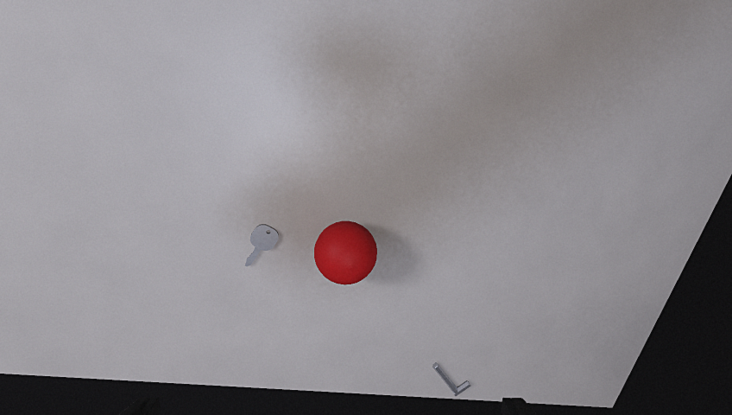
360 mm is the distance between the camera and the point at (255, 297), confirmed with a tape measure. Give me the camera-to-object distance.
360 mm

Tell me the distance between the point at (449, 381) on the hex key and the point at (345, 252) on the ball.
232 mm

